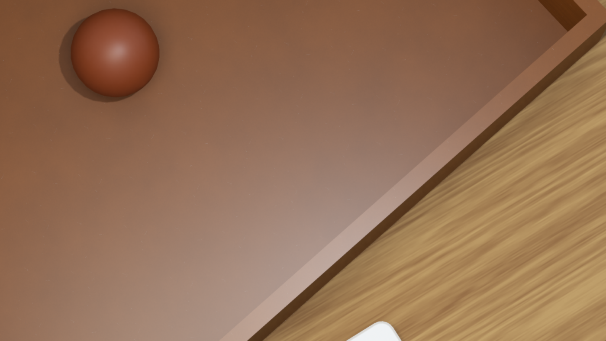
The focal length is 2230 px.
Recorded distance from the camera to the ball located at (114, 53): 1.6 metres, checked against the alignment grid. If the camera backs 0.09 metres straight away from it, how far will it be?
1.69 metres
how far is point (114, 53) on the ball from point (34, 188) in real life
around 0.13 metres
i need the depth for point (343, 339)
around 1.63 metres
